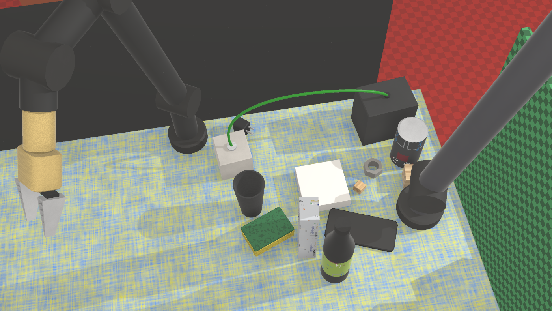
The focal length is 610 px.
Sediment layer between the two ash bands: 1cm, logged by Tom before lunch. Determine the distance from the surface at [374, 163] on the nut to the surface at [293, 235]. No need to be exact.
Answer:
About 26cm.
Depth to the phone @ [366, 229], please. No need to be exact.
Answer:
About 133cm.
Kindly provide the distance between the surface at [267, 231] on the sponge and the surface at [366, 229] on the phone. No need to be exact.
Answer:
It comes to 22cm.
